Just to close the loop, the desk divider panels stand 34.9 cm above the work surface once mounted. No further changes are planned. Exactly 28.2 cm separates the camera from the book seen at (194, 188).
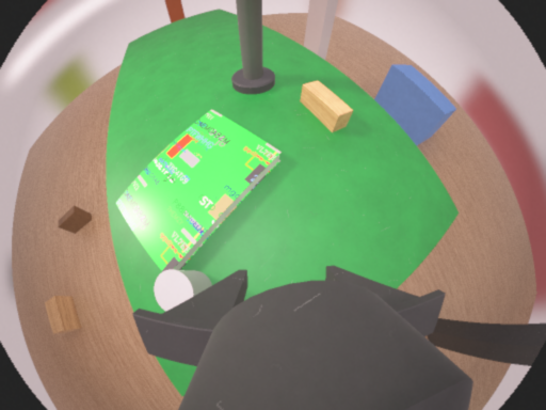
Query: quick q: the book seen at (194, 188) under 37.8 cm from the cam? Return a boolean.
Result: True
